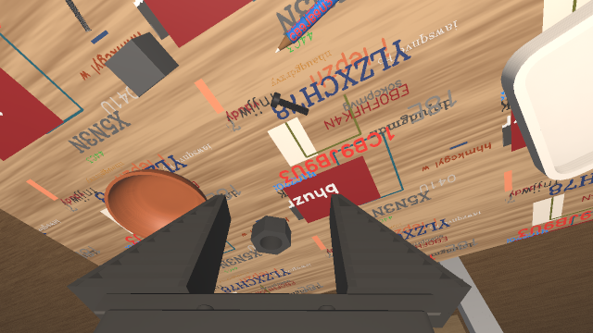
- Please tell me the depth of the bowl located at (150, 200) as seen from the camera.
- About 26 cm.
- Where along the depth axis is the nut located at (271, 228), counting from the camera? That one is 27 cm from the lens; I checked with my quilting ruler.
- 27 cm.
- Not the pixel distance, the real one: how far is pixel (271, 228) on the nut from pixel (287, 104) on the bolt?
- About 13.5 cm.
